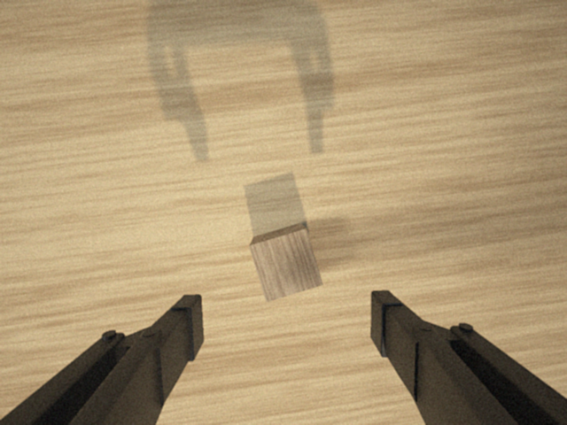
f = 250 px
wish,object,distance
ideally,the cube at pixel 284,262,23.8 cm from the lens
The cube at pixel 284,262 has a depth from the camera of 19.4 cm.
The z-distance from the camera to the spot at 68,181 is 22.7 cm.
